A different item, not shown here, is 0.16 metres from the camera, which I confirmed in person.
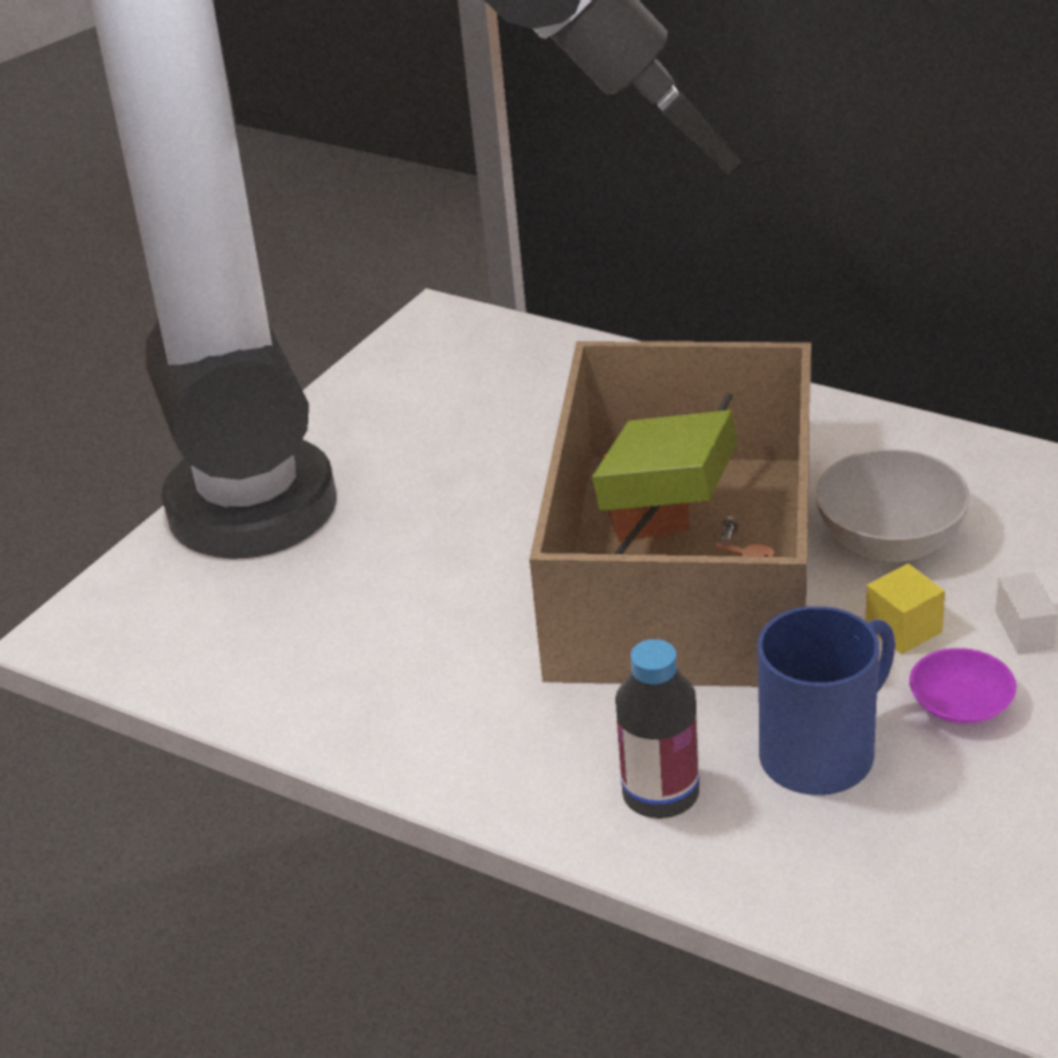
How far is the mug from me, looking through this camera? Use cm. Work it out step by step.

True size ≈ 8.2 cm
Endpoints: (759, 689), (875, 712)
Apparent size = sqrt((875 - 759)^2 + (712 - 689)^2) = 118 px
Focal length ≈ 1800 px
Distance from the camera = focal length * true size / apparent size = 1800 * 8.2 / 118 = 125.1 cm
